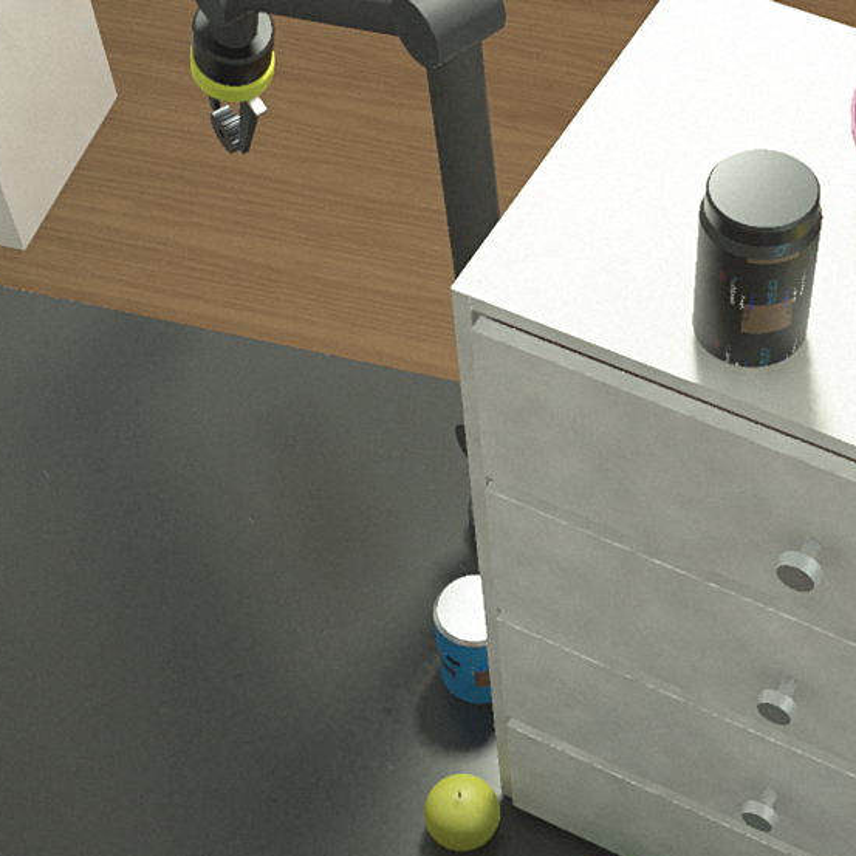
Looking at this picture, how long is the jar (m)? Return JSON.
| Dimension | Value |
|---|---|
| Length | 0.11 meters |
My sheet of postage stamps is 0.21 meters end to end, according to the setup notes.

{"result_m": 0.11}

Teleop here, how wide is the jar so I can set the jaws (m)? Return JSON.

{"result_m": 0.056}

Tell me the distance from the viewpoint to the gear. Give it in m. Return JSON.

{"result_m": 1.565}

